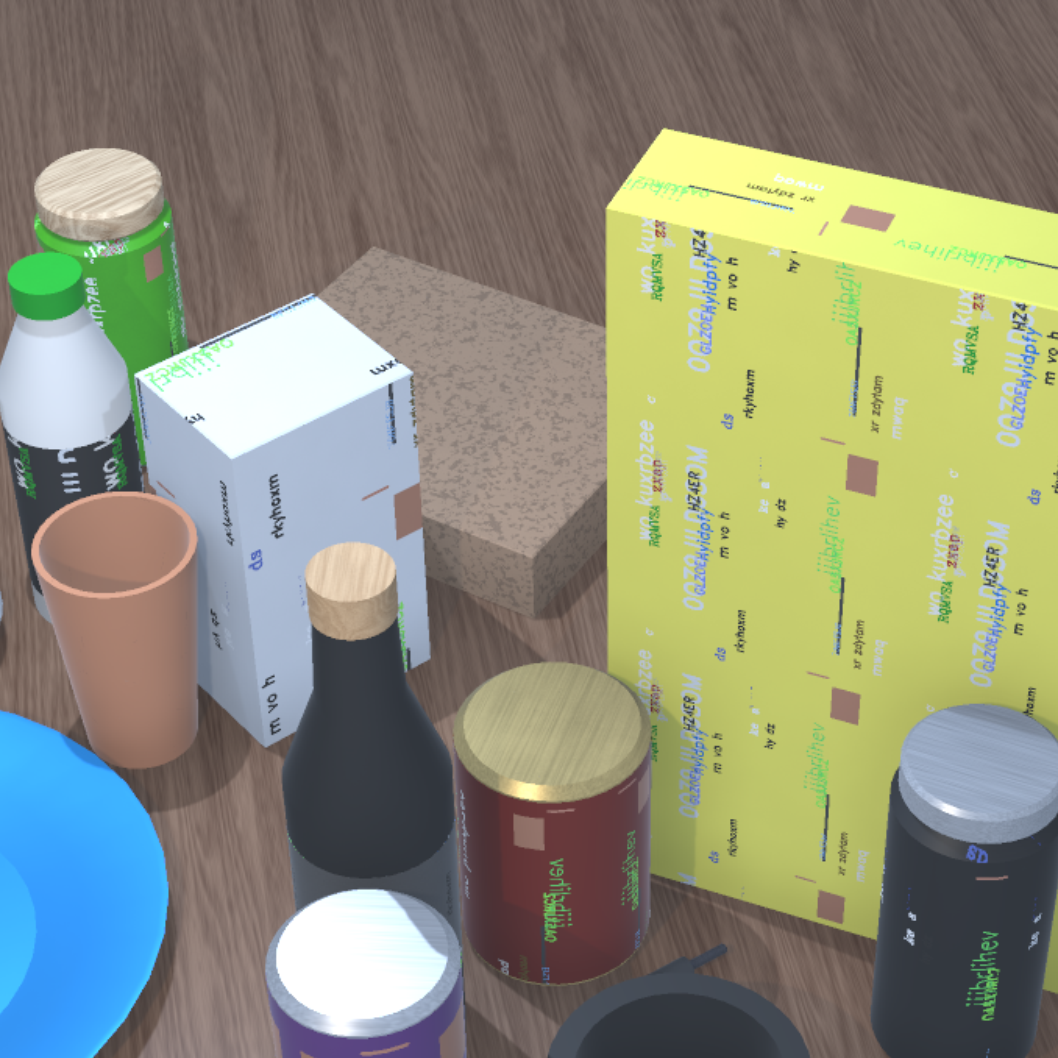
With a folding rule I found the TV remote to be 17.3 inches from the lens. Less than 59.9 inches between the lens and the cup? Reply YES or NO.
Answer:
YES
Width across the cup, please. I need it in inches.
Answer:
Looks like 2.2 inches.
